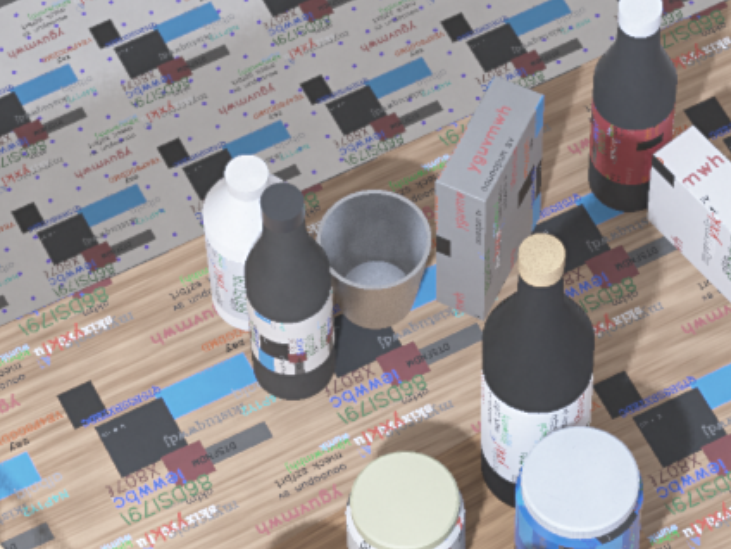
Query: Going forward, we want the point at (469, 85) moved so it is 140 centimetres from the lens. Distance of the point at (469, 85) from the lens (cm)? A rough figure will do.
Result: Close to 401 centimetres.
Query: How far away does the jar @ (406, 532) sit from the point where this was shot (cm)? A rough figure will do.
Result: That's 271 centimetres.
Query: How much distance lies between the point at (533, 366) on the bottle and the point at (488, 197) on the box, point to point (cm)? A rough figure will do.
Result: Estimated: 16 centimetres.
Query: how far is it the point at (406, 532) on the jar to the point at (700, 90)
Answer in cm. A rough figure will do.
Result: Somewhere around 48 centimetres.
